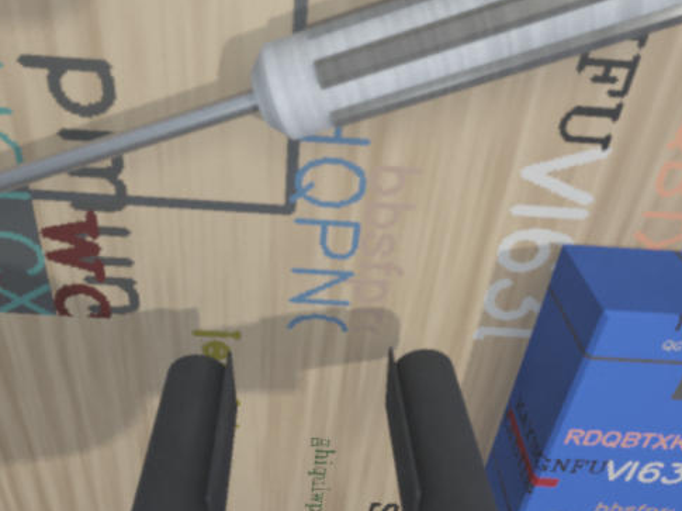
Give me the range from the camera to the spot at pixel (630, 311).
roughly 10.2 centimeters
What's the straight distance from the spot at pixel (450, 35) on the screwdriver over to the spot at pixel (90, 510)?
roughly 15.6 centimeters
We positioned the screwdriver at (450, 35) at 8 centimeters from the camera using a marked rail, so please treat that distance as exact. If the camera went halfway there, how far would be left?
4 centimeters
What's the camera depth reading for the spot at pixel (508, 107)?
roughly 10.3 centimeters
